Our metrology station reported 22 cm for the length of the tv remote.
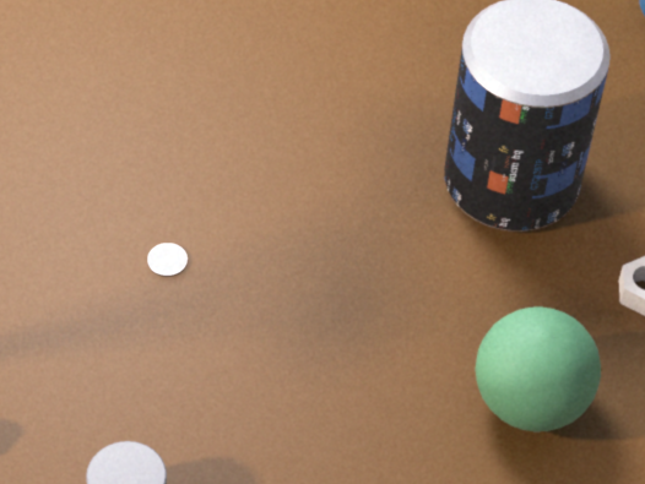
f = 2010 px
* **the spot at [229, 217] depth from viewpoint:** 107.5 cm
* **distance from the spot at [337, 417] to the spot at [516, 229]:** 15.1 cm
